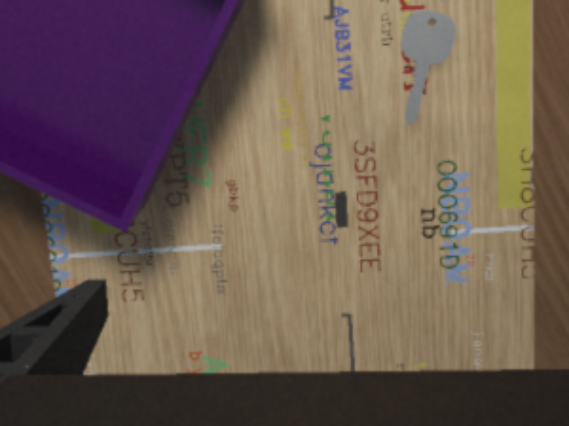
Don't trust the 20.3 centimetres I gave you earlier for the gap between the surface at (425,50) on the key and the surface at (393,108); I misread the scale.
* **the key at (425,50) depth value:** 37.4 centimetres.
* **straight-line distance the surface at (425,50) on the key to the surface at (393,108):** 3.4 centimetres.
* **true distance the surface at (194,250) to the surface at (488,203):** 15.8 centimetres.
